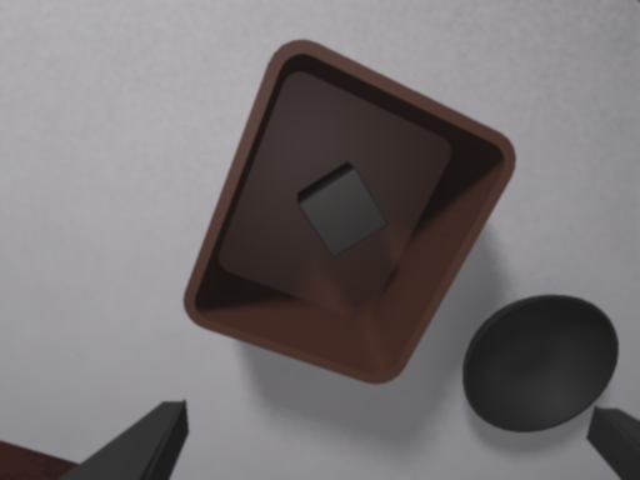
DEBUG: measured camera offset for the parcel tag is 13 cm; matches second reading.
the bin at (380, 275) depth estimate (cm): 33.5
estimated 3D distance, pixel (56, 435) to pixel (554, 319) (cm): 47.3
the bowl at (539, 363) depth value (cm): 37.1
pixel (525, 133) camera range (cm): 31
